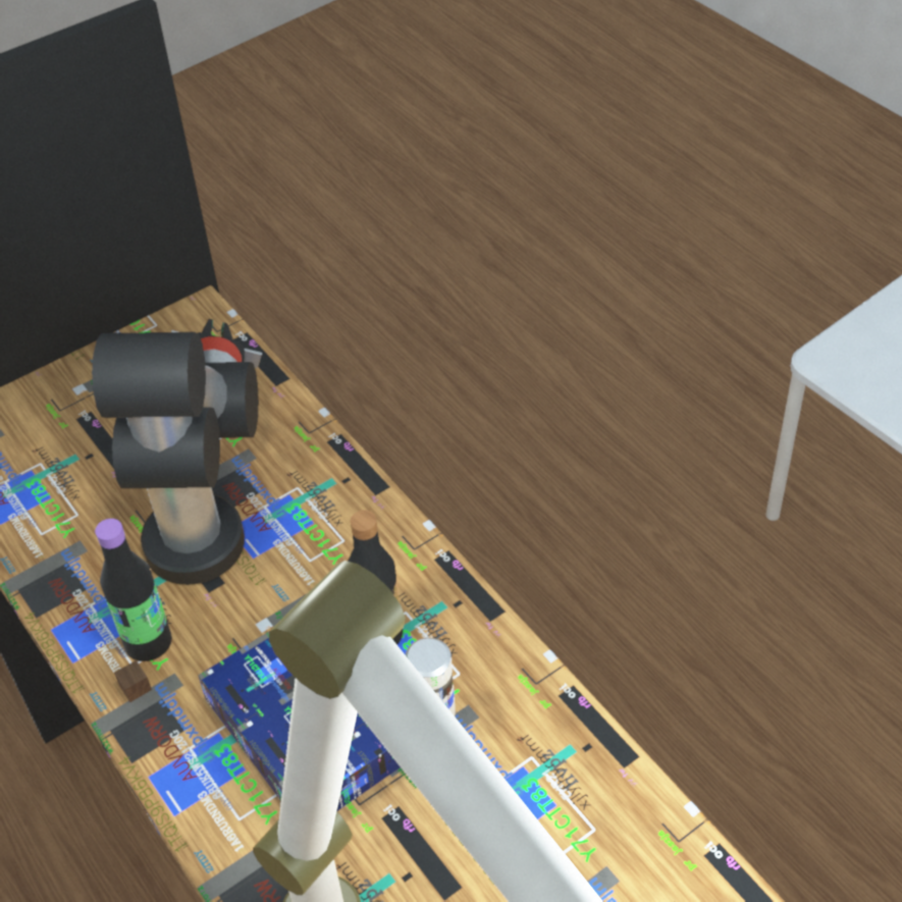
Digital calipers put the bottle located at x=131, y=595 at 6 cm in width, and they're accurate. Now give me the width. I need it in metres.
It's 0.06 m.
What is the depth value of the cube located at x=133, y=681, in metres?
The camera is 1.83 m from the cube located at x=133, y=681.
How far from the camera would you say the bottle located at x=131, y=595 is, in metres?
That's 1.78 m.
